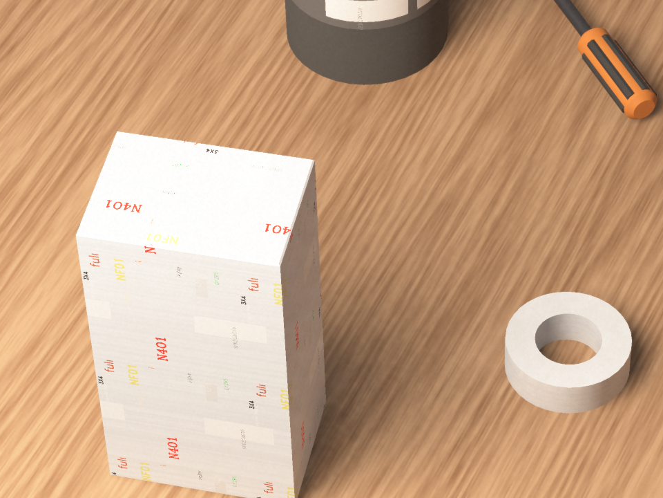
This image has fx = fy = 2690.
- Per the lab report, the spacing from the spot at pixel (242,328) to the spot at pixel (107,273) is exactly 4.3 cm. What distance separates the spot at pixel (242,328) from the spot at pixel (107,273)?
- 4.3 cm
